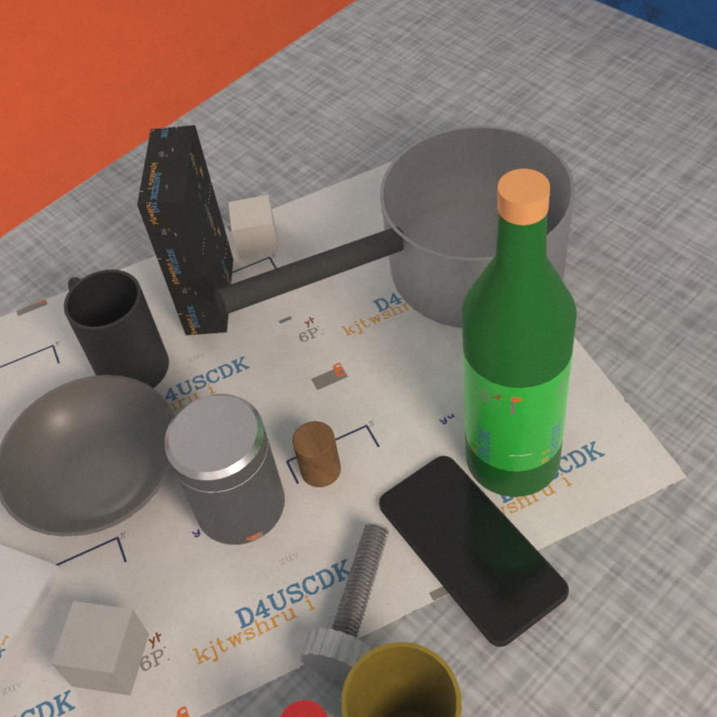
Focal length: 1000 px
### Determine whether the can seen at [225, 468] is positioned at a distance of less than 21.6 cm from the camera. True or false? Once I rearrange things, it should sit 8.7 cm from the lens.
False.

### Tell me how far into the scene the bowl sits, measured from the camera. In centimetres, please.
About 85.7 cm.

